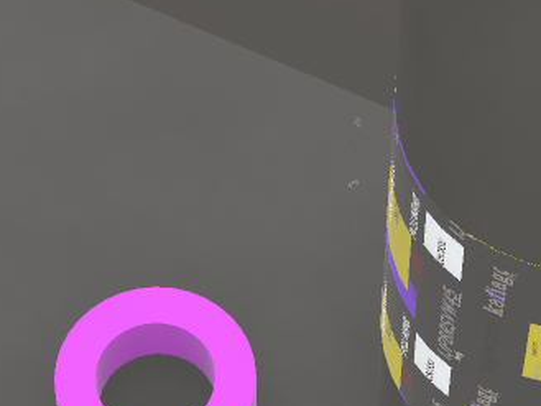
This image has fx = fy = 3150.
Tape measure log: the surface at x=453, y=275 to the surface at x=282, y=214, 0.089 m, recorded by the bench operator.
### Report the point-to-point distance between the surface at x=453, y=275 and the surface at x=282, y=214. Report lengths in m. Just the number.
0.089

